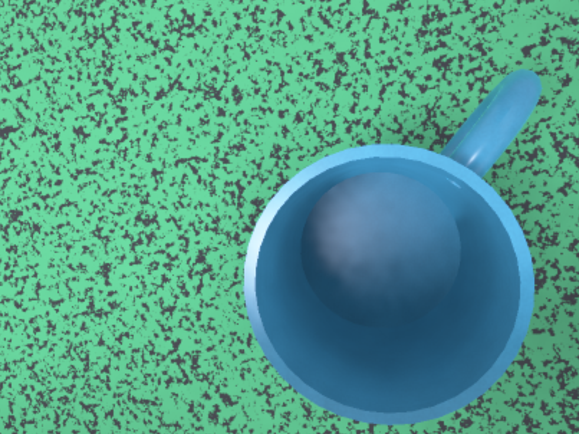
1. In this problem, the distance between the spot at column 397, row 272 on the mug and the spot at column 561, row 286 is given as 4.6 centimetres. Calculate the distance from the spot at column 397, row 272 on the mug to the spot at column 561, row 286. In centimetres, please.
4.6
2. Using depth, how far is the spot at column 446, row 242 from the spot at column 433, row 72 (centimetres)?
5
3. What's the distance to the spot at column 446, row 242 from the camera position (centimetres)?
16.3
